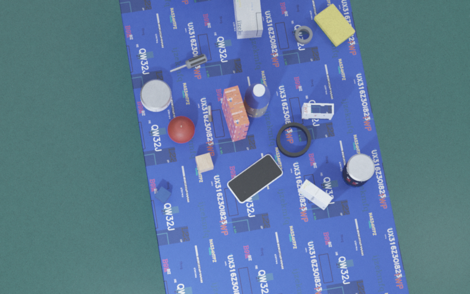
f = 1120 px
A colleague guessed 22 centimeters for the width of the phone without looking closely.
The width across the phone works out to 7 centimeters.
